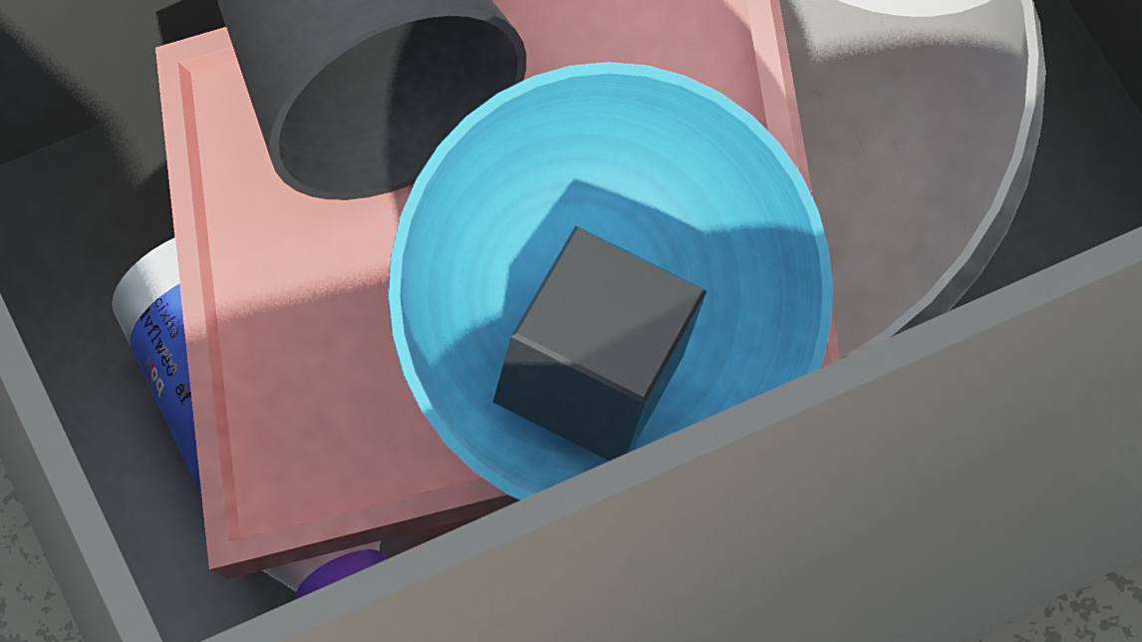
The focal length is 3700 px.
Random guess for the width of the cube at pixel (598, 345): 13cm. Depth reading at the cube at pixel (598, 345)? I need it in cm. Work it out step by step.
True span ≈ 4.5 cm
Endpoints: (527, 309), (669, 381)
Span in pixels = sqrt((669 - 527)^2 + (381 - 309)^2) = 159 px
Depth = focal length * true span / span in pixels = 3700 * 4.5 / 159 = 104.7 cm
